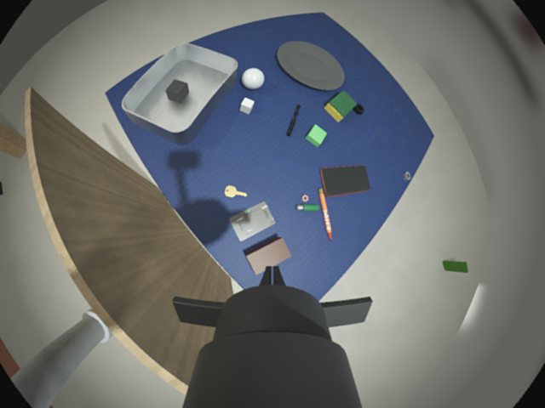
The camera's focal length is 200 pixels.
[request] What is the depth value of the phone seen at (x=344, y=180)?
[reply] 474 mm
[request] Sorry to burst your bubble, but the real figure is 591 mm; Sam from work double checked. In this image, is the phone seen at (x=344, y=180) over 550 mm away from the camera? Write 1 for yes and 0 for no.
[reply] 1
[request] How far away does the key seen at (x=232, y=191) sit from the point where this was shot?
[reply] 507 mm
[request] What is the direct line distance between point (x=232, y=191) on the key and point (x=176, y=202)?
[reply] 153 mm
